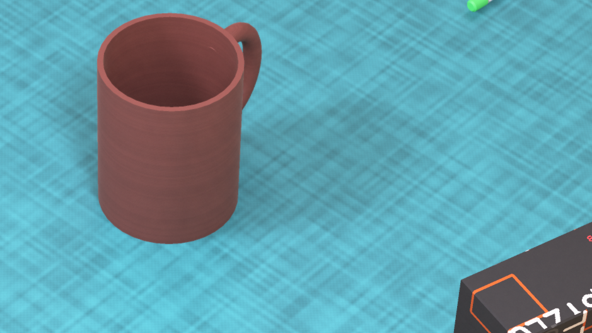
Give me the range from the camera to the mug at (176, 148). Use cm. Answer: 124.8
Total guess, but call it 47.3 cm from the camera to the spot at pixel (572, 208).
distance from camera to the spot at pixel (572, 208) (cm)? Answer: 132.8
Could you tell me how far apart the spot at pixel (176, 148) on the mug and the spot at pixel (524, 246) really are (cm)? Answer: 19.3
